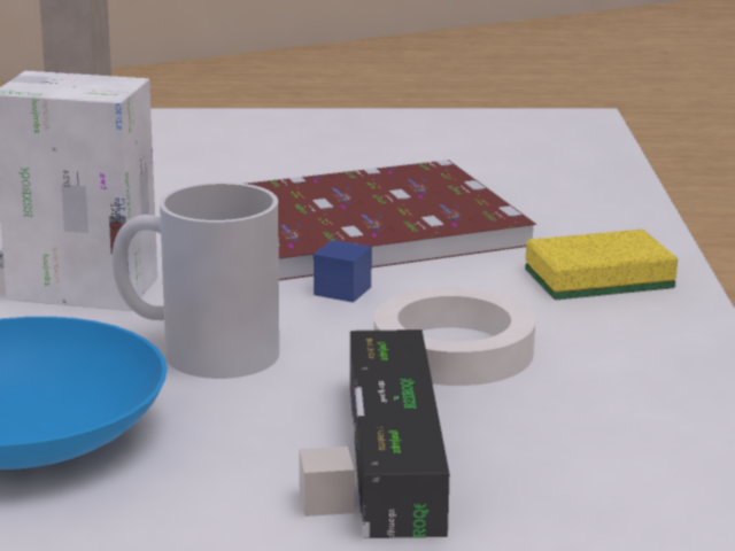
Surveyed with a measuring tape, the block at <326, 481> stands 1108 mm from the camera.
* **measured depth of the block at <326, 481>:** 1108 mm
